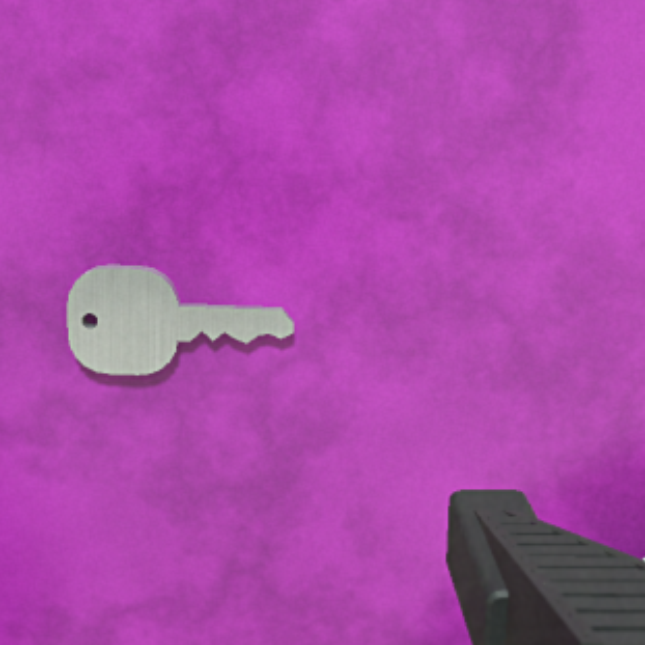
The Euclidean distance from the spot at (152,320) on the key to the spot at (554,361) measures 100mm.
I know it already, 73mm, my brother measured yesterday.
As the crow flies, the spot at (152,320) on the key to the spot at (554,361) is 73mm.
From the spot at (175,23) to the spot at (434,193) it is 53mm.
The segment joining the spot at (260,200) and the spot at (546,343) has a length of 58mm.
